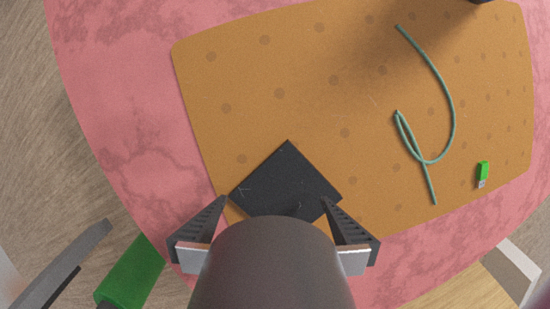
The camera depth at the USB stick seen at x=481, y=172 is 20 centimetres.
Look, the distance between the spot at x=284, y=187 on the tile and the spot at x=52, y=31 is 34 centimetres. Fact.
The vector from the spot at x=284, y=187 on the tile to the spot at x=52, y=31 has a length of 34 centimetres.
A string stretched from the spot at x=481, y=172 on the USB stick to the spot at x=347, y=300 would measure 26 centimetres.
